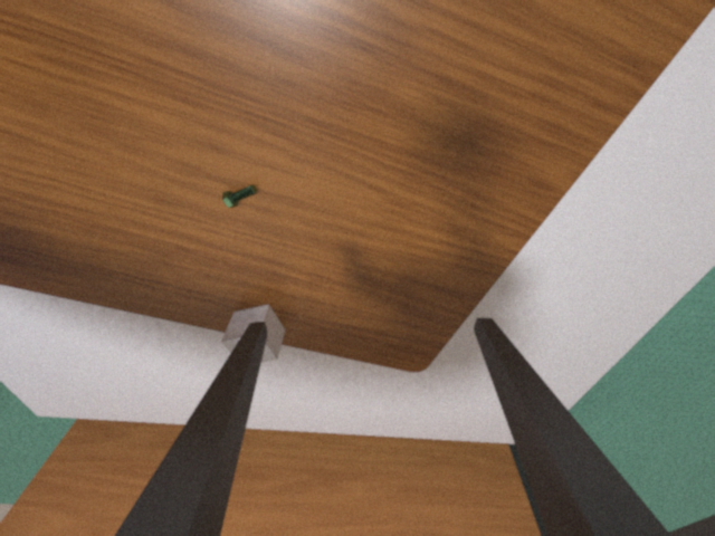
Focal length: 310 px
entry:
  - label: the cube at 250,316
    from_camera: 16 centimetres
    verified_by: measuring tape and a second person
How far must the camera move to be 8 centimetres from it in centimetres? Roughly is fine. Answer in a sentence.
It works out to 8 centimetres.
